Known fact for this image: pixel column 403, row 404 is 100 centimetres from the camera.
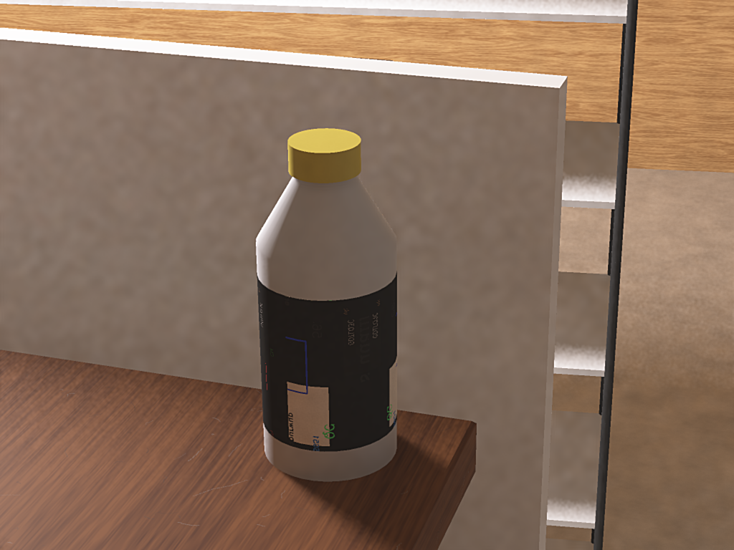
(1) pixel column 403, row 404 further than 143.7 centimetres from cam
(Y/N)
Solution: N
